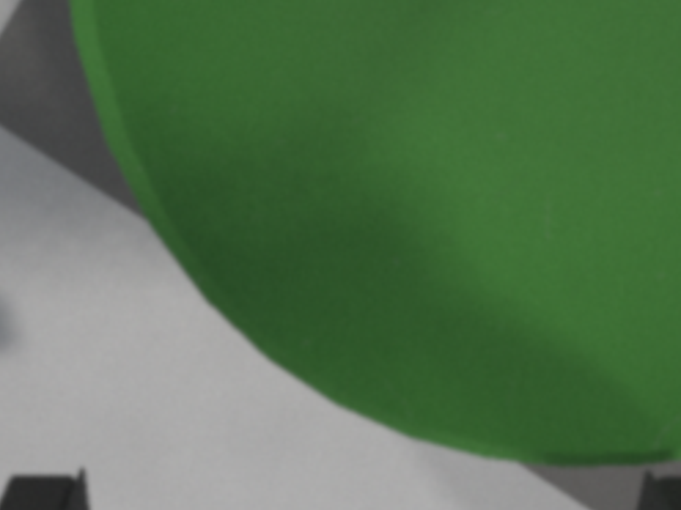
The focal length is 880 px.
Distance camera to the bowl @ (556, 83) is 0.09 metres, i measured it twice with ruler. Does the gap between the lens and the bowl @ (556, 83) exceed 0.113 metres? Nope.
